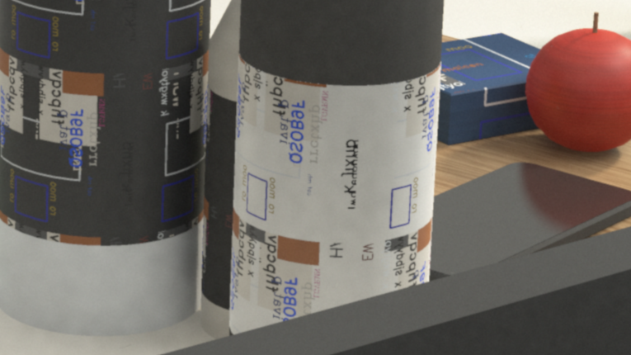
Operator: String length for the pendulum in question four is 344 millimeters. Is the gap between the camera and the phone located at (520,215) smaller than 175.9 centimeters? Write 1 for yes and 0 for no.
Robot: 1
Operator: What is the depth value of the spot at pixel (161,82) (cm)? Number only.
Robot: 124.3
